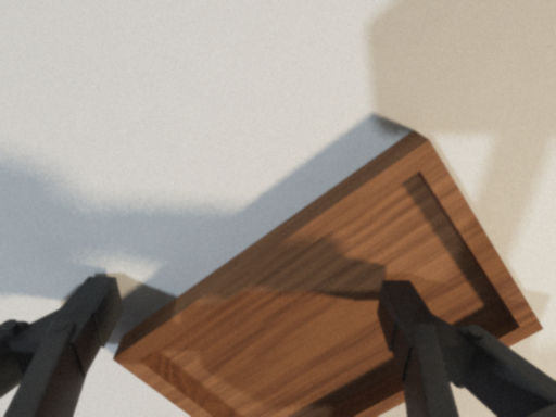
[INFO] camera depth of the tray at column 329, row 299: 149 mm
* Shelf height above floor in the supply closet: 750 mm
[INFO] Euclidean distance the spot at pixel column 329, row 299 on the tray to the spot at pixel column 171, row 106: 91 mm
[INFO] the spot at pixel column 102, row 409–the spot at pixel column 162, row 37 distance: 161 mm
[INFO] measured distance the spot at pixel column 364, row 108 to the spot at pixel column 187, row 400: 132 mm
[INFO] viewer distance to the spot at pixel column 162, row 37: 110 mm
